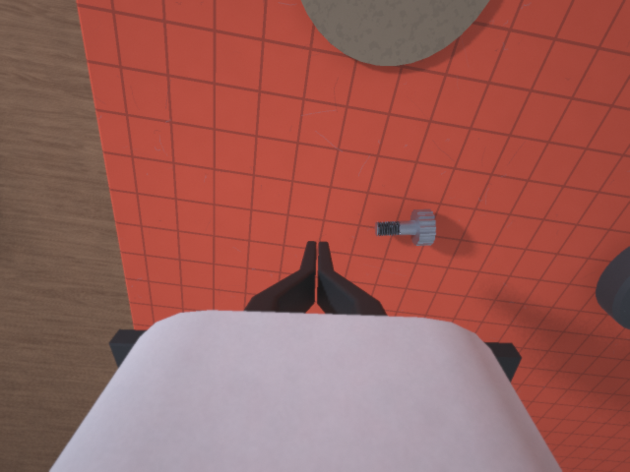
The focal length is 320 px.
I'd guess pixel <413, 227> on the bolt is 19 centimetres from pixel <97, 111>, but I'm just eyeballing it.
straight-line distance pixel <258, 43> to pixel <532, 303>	28 centimetres
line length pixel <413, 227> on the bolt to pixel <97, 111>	20 centimetres
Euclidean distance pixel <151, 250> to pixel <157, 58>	13 centimetres
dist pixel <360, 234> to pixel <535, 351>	21 centimetres
